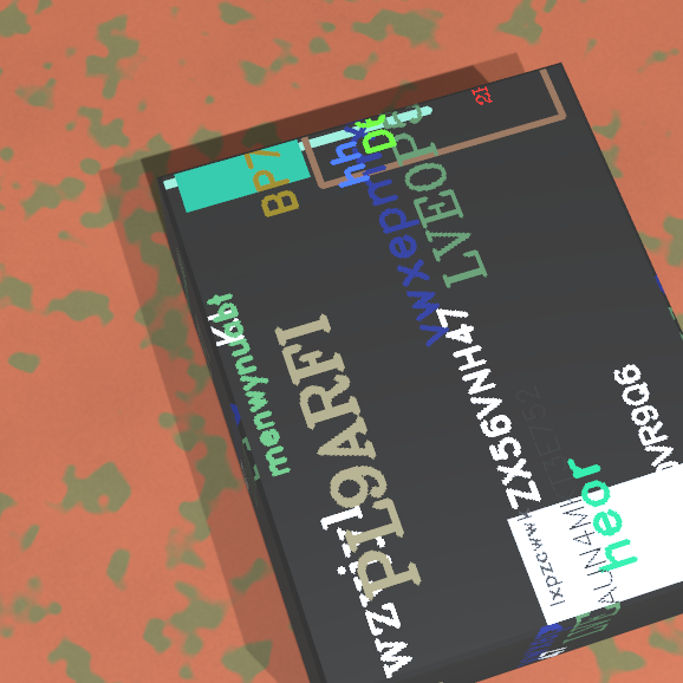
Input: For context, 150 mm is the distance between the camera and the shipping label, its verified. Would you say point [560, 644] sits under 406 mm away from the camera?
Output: yes
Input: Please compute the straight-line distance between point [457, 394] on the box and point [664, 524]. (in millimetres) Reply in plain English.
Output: Looks like 37 mm.
